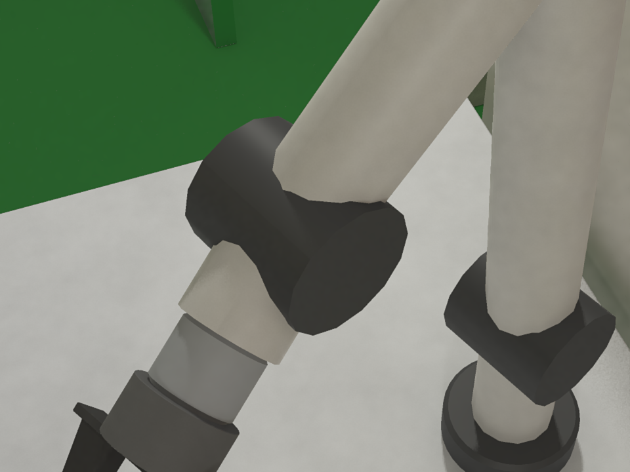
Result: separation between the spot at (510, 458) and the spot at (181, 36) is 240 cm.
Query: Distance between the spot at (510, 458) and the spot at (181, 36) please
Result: 240 cm
